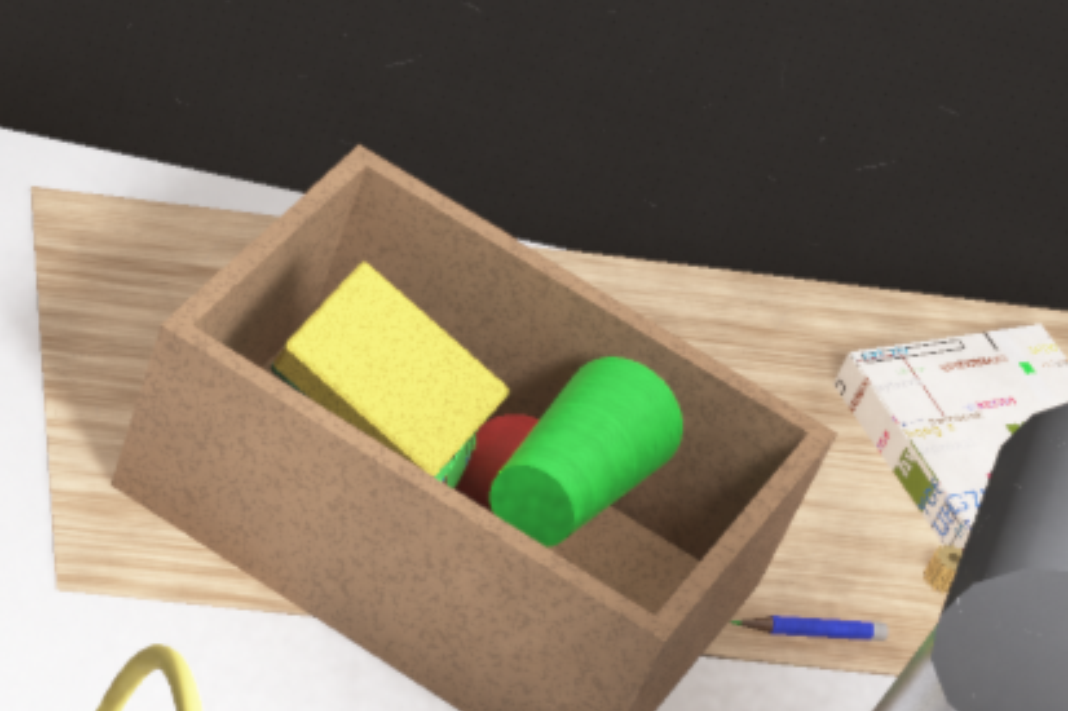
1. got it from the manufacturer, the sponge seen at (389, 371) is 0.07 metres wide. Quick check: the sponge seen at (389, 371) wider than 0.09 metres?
no
